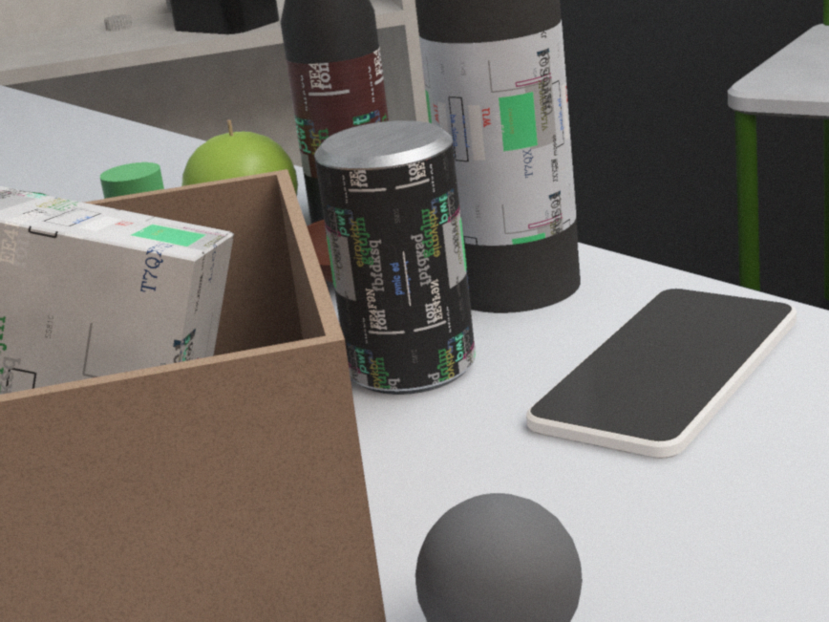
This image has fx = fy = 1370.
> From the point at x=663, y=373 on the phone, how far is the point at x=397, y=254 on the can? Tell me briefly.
Close to 13.7 cm.
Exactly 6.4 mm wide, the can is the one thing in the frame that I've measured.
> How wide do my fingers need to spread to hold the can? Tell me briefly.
I think there's been a mix-up: it looks like 6.4 cm, not 6.4 mm.
